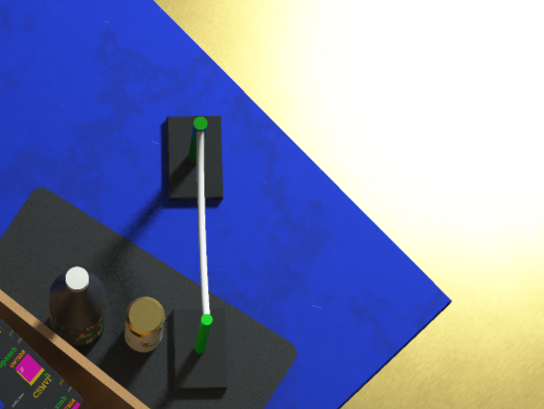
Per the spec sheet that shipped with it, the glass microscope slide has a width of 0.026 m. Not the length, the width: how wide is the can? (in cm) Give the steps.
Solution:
Depth ≈ 340.7 cm
Edge pixels: (126, 323), (162, 326)
Size in pixels = √((162 - 126)² + (326 - 323)²) = 36 px
Focal length ≈ 2510 px
Real size = depth · size in pixels / focal length = 340.7 · 36 / 2510 = 4.9 cm
